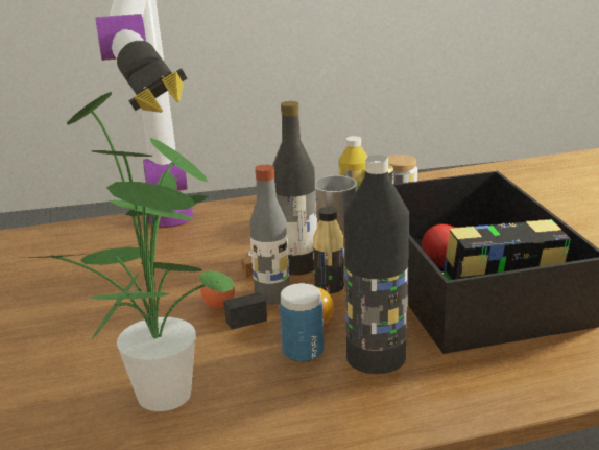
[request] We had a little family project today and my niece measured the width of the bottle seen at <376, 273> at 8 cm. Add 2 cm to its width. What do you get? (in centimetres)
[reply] 10
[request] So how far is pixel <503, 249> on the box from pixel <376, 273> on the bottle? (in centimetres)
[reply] 24
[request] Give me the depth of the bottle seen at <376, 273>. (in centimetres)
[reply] 105
